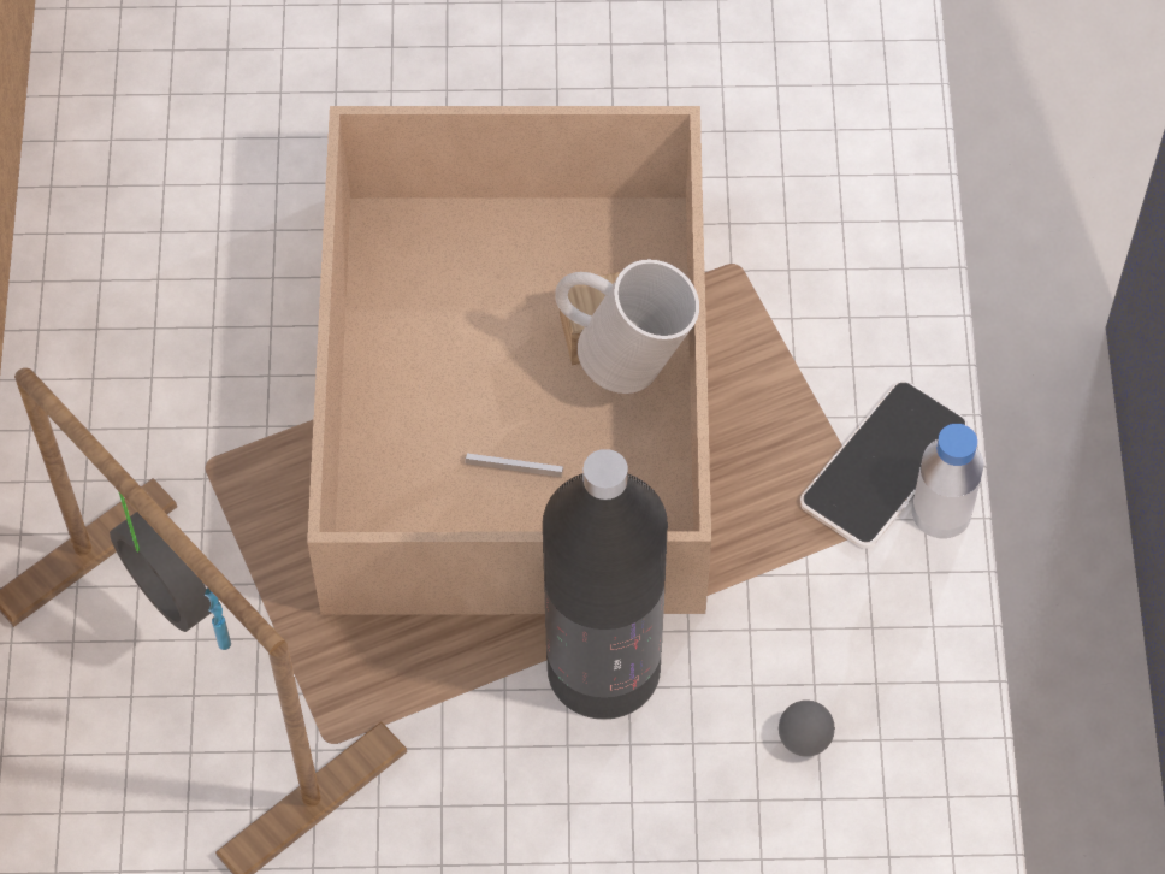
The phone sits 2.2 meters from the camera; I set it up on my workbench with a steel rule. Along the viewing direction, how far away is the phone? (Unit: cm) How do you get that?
Distance = 220.0 cm (your figure)
So the depth is 220.0 cm.
